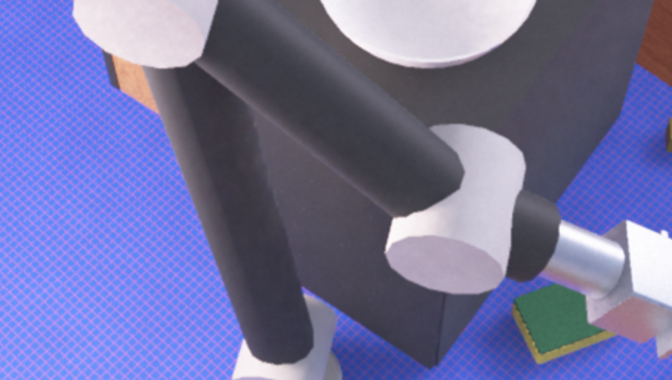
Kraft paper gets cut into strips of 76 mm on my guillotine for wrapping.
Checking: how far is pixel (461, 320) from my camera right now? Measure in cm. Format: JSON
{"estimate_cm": 151.5}
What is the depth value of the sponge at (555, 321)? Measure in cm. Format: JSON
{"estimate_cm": 152.8}
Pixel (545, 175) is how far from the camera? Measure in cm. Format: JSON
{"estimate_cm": 149.2}
